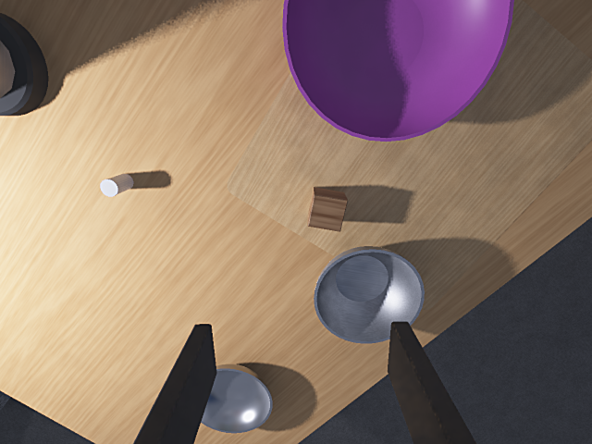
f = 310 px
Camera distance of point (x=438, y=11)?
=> Around 26.6 cm.
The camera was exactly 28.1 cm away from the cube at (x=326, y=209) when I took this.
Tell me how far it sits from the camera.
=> 28.1 cm.
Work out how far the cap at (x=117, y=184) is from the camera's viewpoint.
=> Around 28.3 cm.
